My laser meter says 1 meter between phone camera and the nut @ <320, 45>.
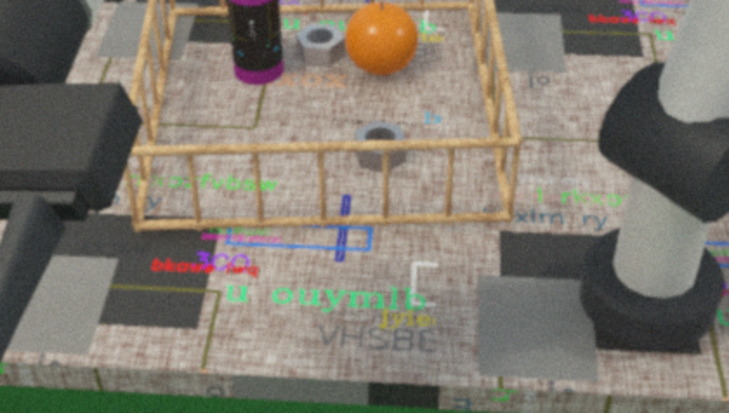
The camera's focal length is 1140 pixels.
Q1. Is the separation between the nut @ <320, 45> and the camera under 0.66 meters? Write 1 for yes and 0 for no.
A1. 0

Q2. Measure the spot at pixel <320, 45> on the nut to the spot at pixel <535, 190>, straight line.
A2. 0.241 meters

